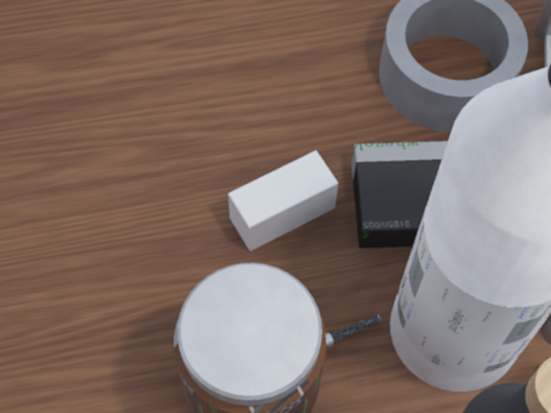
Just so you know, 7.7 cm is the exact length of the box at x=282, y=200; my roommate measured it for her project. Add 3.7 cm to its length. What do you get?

11.4 cm

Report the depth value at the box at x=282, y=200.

About 65.1 cm

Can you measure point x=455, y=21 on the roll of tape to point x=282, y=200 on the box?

About 21.7 cm

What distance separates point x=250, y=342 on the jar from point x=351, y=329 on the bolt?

About 12.3 cm

